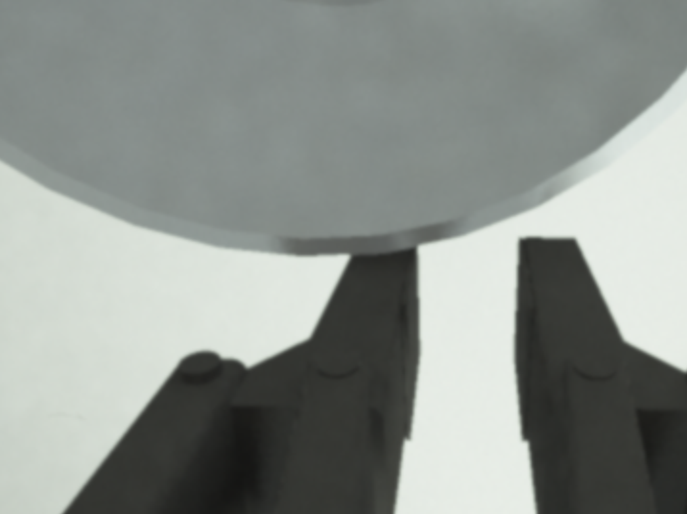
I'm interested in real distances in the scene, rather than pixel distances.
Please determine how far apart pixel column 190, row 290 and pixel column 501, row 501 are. about 9.3 cm
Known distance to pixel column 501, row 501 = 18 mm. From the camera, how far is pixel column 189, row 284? about 16 cm
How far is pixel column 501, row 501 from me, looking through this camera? About 18 cm, going by the photo. Is 18 mm a typo?
